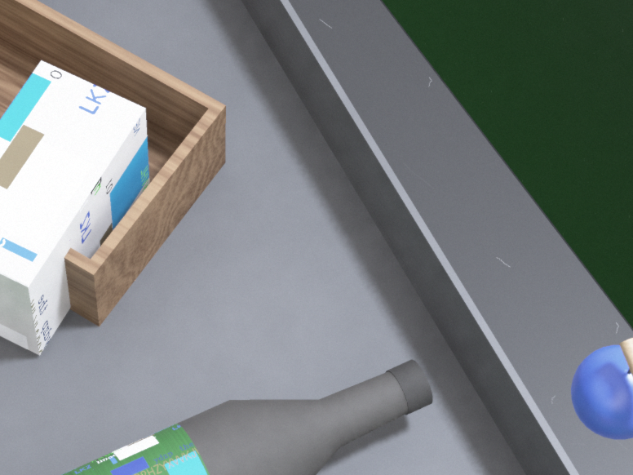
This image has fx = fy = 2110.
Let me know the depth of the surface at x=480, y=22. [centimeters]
190.6

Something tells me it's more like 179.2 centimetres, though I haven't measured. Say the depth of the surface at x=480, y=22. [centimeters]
190.6

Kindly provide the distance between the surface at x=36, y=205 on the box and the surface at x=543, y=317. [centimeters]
34

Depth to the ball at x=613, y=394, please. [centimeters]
87.3

